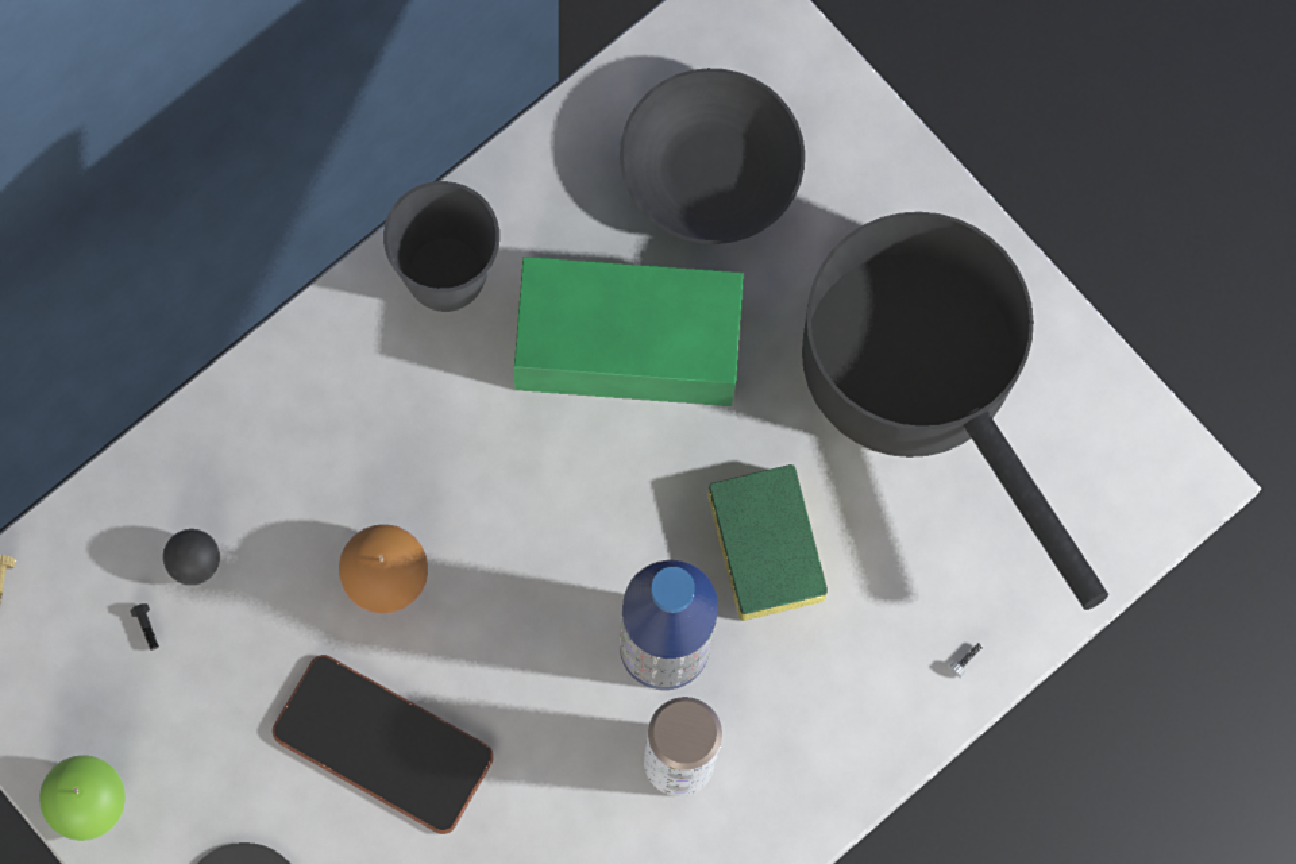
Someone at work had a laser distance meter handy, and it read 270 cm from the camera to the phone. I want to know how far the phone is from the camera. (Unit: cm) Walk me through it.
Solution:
Depth ≈ 270.0 cm (your figure)
Answer: 270.0 cm
